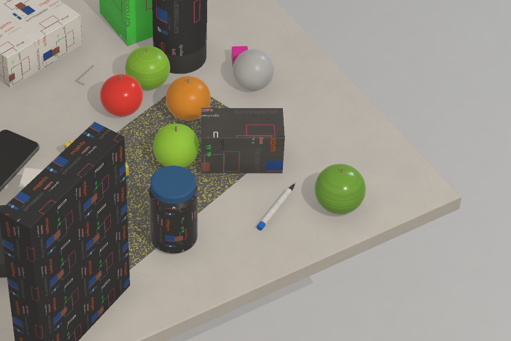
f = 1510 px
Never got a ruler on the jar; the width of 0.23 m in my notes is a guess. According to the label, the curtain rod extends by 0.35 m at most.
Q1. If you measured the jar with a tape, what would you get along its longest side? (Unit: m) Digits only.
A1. 0.13

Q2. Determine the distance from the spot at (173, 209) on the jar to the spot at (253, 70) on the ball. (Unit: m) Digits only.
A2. 0.36

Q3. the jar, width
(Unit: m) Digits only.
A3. 0.07

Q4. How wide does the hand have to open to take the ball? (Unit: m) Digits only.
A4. 0.06

